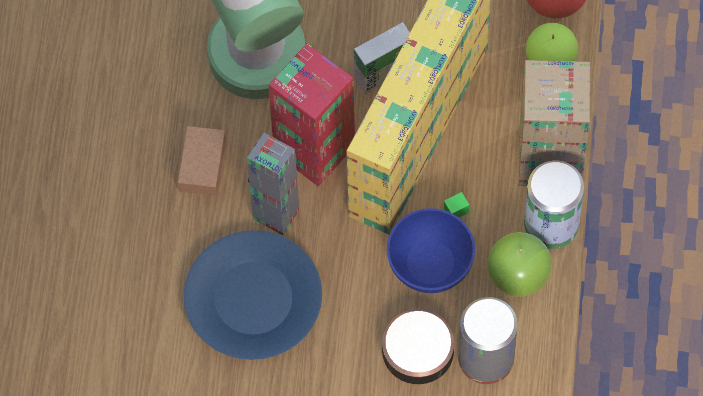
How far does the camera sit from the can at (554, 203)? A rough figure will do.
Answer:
3.9 m
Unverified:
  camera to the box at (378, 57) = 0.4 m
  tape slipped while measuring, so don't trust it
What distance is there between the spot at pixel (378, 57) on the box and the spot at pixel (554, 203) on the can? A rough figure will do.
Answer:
0.3 m
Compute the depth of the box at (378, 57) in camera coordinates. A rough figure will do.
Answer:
4 m
